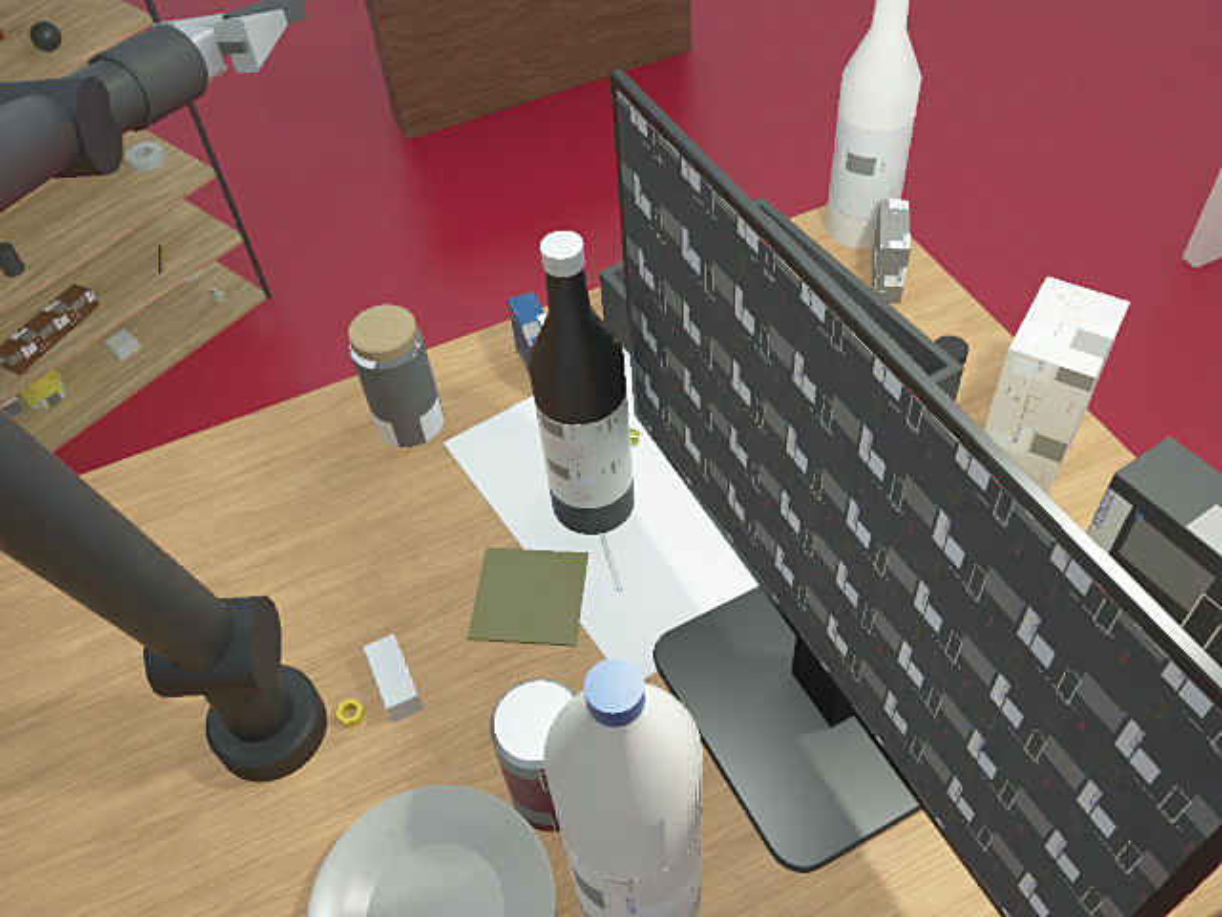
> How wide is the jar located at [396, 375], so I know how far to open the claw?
Something like 6.2 cm.
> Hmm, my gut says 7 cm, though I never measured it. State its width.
That'd be about 6.2 cm.
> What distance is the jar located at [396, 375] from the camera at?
Roughly 98.4 cm.
